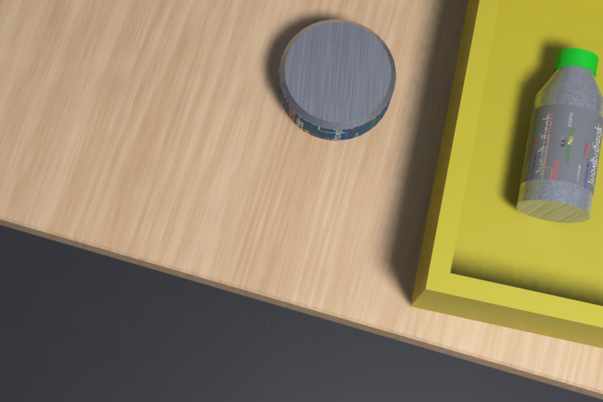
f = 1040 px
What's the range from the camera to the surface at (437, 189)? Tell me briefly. Estimated at 0.73 meters.
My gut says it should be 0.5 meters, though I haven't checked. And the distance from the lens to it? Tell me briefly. Roughly 0.73 meters.
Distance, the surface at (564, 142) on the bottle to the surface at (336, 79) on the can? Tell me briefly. I get 0.17 meters.
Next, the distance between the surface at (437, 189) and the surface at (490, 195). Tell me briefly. ~0.05 meters
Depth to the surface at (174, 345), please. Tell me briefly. It's about 1.44 meters away.
